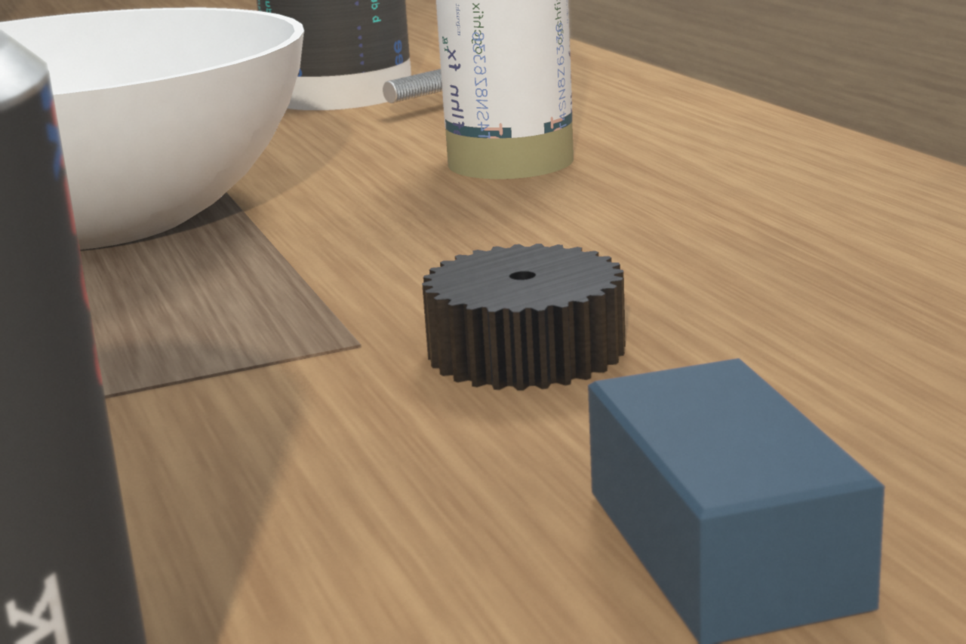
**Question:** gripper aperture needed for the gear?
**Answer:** Approximately 49 millimetres

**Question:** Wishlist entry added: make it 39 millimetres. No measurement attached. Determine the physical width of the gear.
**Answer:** Approximately 49 millimetres

